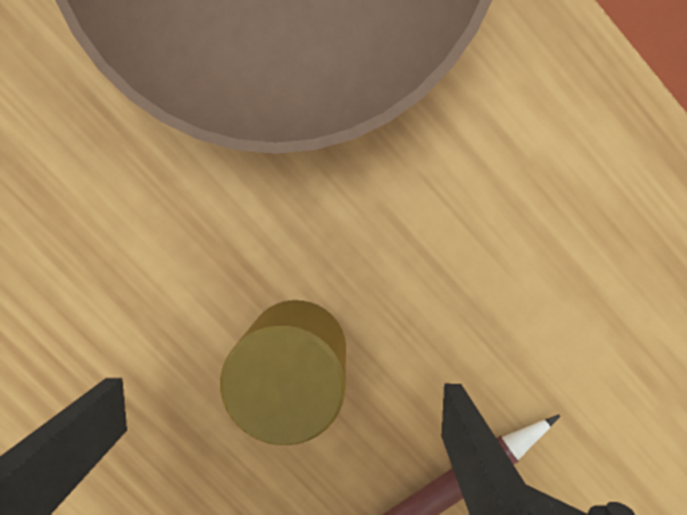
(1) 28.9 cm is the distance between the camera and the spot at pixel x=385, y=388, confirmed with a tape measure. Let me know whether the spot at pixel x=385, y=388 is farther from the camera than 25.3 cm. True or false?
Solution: True
